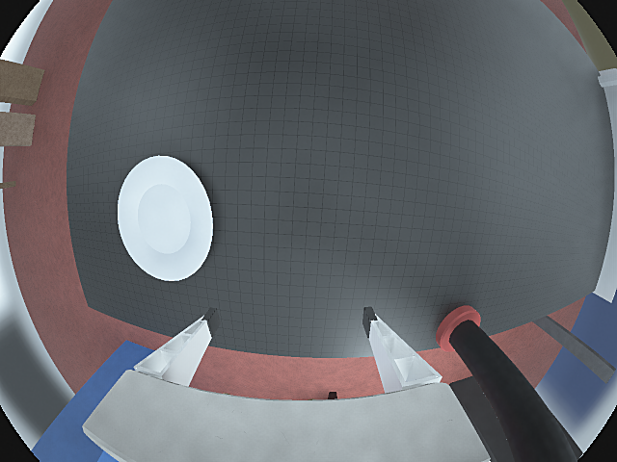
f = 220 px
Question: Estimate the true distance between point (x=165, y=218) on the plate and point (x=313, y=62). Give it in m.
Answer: Close to 0.28m.

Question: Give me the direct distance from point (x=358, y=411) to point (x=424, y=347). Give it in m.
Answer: Roughly 0.35m in a straight line.

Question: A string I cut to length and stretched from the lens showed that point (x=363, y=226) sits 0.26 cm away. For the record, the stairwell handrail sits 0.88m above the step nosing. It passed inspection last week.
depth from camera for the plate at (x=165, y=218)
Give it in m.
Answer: 0.26m from the camera.

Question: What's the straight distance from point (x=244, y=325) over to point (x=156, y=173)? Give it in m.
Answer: Straight line: 0.25m.

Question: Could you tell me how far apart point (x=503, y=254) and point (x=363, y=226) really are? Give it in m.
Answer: About 0.28m, straight-line.

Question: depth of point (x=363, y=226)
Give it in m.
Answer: I think there's been a mix-up: it looks like 0.26m, not 0.26 cm.

